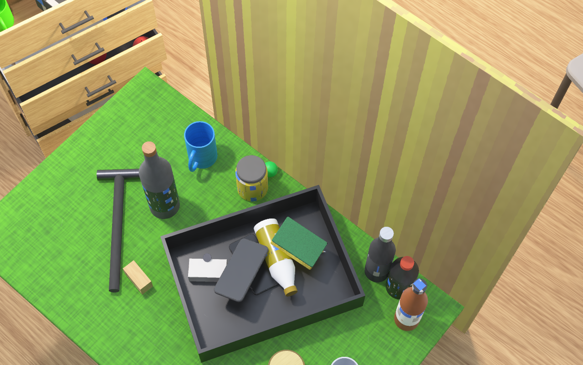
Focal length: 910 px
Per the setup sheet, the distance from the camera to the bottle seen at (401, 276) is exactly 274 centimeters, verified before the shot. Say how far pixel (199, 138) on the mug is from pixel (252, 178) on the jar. 30 centimeters.
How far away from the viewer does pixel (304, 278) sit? 291 centimeters.
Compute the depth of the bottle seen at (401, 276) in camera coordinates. 274 centimeters.
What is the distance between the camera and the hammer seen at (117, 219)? 296 centimeters.
